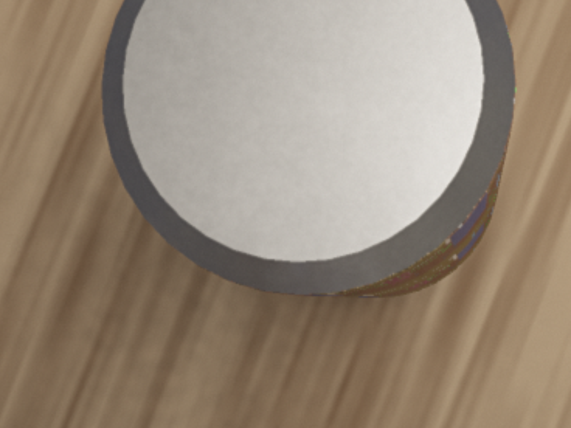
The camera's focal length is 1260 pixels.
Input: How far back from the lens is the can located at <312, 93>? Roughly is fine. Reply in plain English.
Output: The distance between the lens and the can located at <312, 93> is 6 in.
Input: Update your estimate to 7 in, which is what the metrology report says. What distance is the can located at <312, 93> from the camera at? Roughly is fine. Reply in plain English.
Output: The range from the camera to the can located at <312, 93> is 7 in.
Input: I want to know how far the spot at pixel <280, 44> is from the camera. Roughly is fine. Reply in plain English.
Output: The spot at pixel <280, 44> has a depth from the camera of 7 in.
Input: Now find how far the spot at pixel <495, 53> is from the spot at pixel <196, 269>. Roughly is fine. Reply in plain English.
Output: Measured point to point, the spot at pixel <196, 269> and the spot at pixel <495, 53> are 7 in apart.
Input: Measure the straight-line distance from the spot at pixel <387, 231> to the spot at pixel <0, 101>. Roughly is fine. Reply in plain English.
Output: The segment joining the spot at pixel <387, 231> and the spot at pixel <0, 101> has a length of 8 in.
